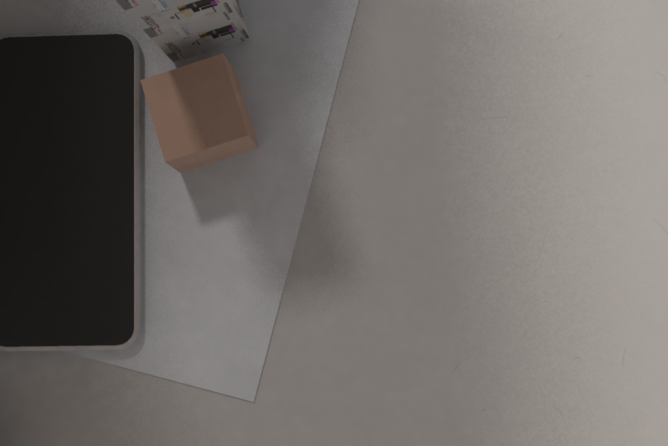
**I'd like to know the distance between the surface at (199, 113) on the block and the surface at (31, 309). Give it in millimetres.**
122 mm

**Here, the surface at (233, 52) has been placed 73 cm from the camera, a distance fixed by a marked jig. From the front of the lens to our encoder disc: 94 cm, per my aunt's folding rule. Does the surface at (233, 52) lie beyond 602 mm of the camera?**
Yes

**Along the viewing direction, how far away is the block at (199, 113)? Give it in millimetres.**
690 mm

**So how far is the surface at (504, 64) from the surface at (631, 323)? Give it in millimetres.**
130 mm

